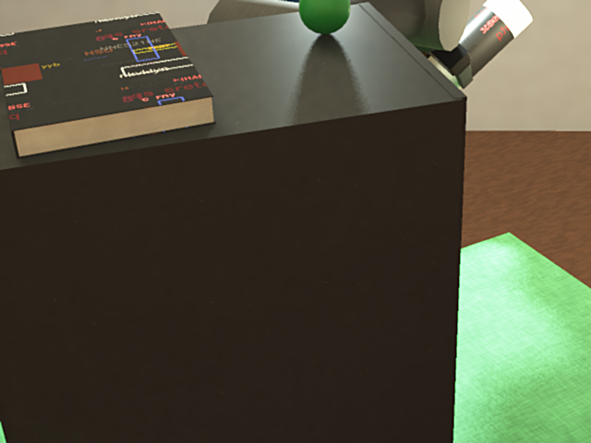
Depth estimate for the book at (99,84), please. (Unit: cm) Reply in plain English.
Its depth is about 84.6 cm.
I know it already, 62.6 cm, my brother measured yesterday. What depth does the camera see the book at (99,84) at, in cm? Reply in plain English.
62.6 cm, going by the figure you gave.
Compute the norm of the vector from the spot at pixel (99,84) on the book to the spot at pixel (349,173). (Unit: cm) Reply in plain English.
Straight line: 17 cm.
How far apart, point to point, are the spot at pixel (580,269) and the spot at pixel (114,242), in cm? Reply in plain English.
Straight line: 196.3 cm.
